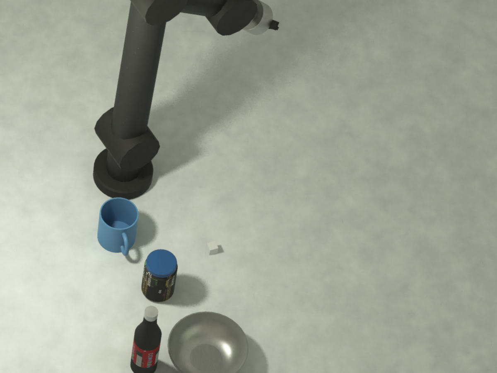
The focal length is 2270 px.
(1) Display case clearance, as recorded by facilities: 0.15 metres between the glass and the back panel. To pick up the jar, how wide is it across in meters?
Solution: 0.07 metres or so.
